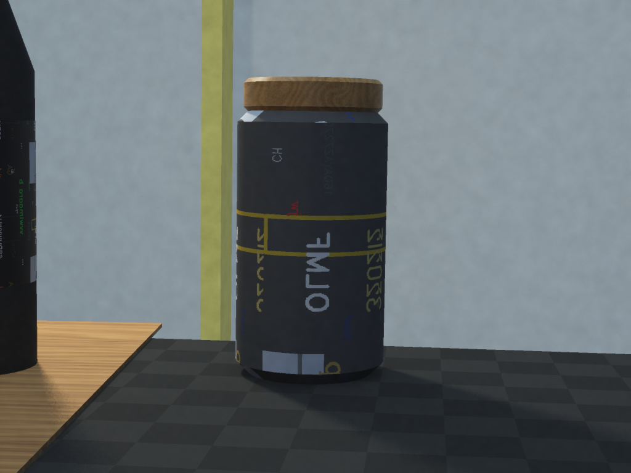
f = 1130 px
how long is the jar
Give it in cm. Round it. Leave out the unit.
14
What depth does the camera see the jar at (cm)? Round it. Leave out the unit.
50
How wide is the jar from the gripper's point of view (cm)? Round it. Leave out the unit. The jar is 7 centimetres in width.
7
